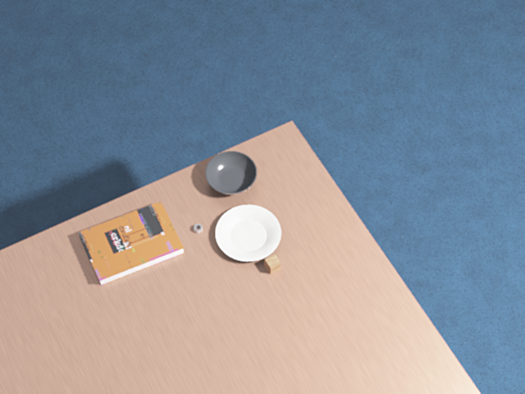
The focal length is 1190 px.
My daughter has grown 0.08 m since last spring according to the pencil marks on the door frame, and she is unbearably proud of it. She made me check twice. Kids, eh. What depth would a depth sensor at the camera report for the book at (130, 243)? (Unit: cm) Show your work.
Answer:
Real size: about 21.1 cm
Edges: (89, 259), (172, 226)
Size in pixels = sqrt((172 - 89)^2 + (259 - 226)^2) = 89 px
Depth = focal length * real size / size in pixels = 1190 * 21.1 / 89 = 282.1 cm
